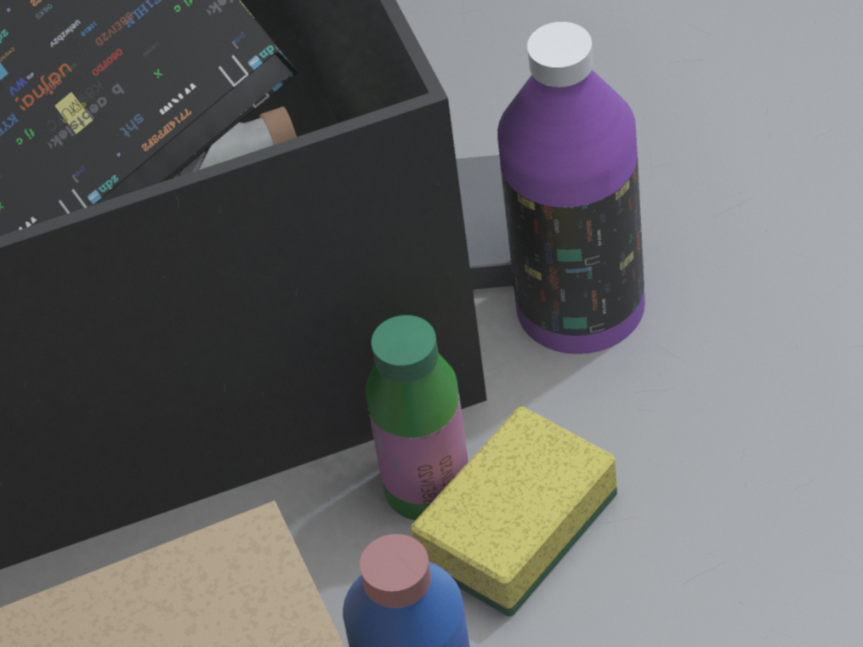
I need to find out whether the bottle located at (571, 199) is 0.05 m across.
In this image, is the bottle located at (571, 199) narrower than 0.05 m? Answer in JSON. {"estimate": false}
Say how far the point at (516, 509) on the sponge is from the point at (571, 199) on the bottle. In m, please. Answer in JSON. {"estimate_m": 0.15}
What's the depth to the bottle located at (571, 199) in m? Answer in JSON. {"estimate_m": 1.28}
